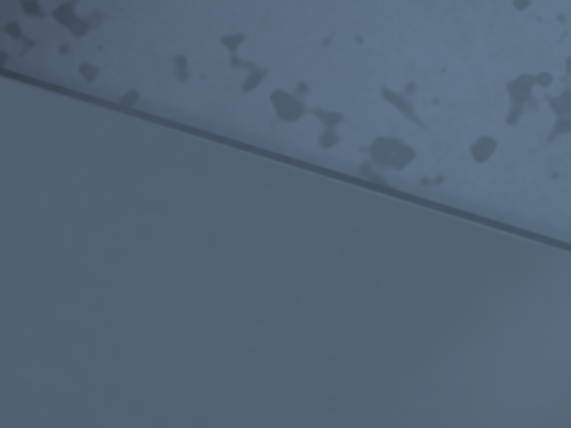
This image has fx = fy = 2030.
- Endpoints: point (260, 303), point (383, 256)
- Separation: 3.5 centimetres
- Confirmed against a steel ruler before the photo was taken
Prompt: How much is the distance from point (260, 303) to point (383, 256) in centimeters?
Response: 3.5 centimetres.

